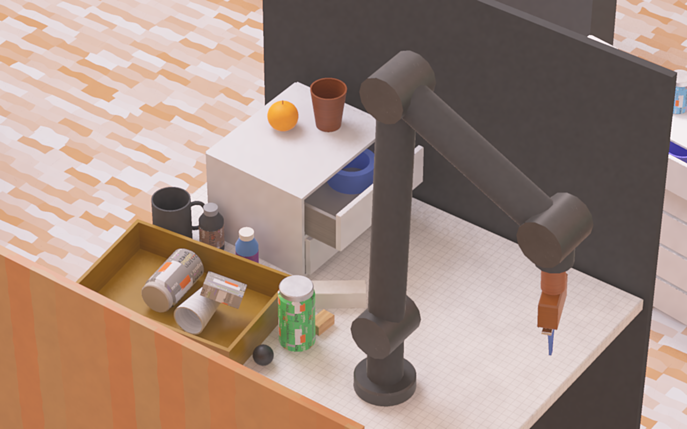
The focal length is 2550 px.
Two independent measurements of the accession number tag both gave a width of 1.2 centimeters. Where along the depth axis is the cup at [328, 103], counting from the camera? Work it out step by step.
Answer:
True size ≈ 6.6 cm
Edges: (312, 105), (344, 105)
Size in pixels = 344 - 312 = 32 px
Distance from the camera = focal length × true size / size in pixels = 2550 × 6.6 / 32 = 525.9 cm
